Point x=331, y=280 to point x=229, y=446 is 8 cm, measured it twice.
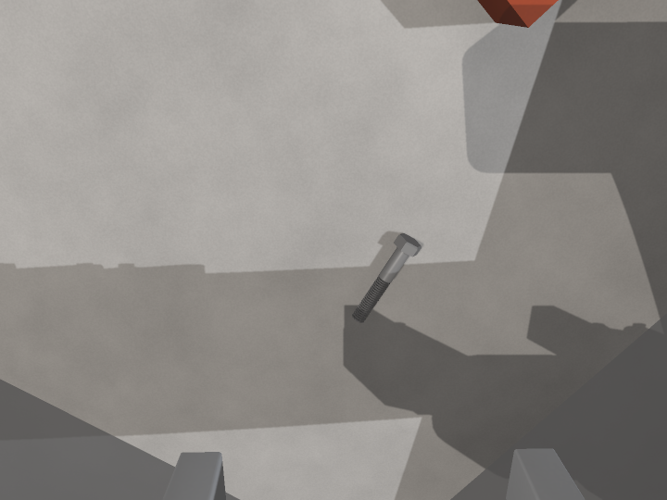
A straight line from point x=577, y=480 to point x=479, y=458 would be 4.1 cm long.
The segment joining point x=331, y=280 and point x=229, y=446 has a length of 8 cm.
